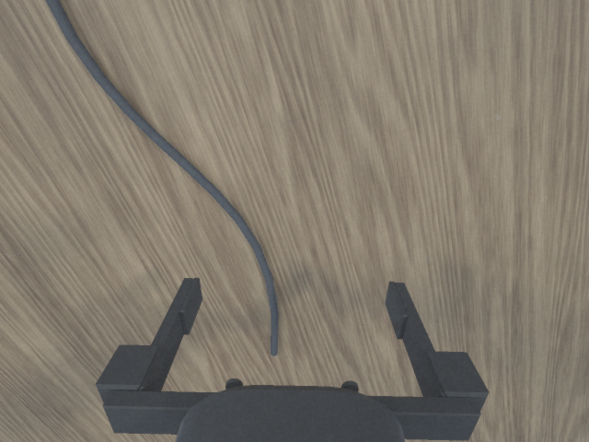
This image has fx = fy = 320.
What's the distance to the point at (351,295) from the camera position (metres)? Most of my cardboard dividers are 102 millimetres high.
0.233 m
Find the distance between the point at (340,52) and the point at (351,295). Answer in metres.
0.156 m
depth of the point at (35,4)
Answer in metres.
0.157 m
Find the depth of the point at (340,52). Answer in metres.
0.164 m
